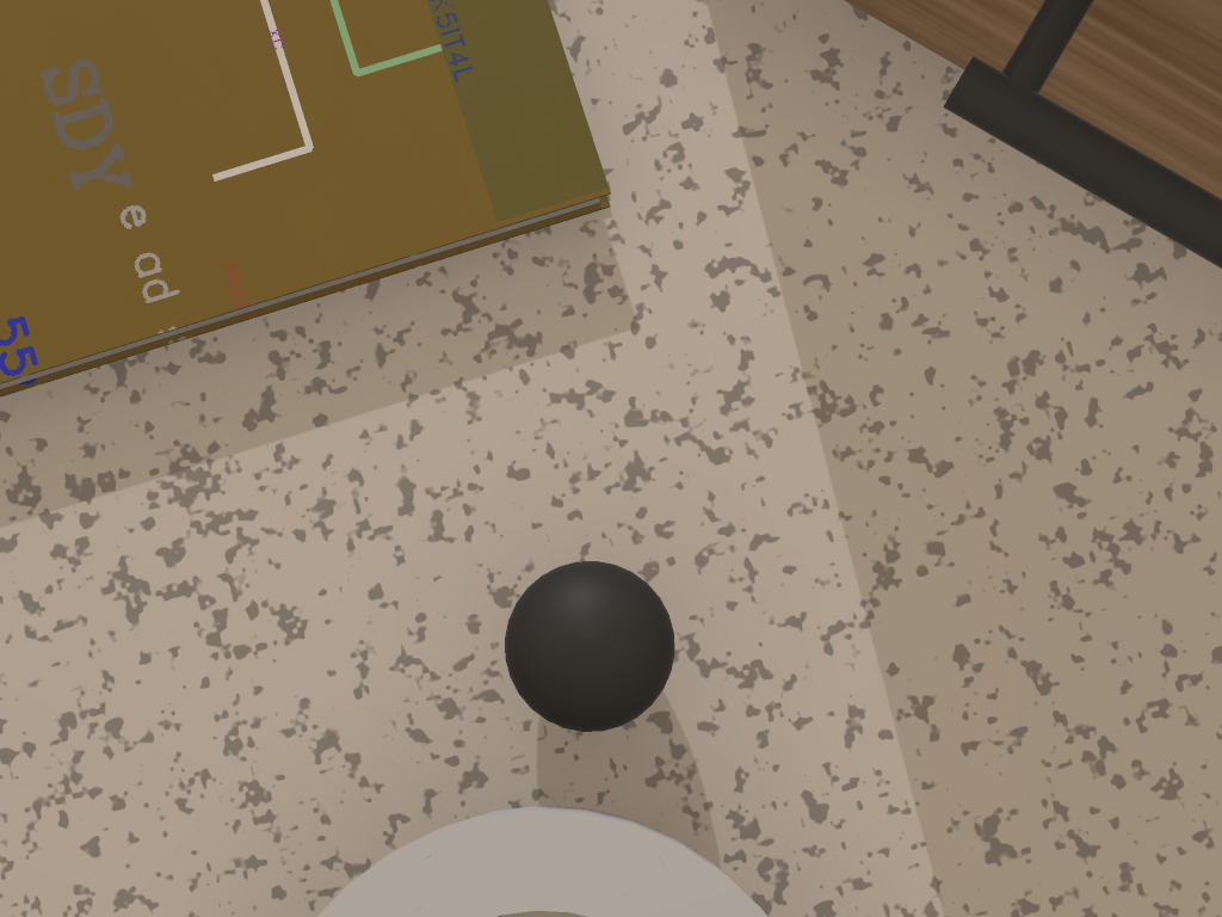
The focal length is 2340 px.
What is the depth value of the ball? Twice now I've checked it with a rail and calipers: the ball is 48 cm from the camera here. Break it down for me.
Distance from the camera ~ 48.0 cm, as given
There's nothing to calculate: the depth is 48.0 cm.
